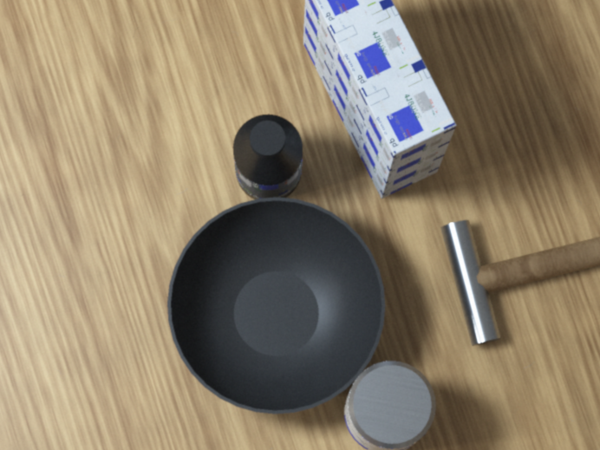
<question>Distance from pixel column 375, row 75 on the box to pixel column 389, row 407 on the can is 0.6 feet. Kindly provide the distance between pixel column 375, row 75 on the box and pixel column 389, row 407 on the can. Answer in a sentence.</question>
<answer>The straight-line distance between pixel column 375, row 75 on the box and pixel column 389, row 407 on the can is 0.6 feet.</answer>
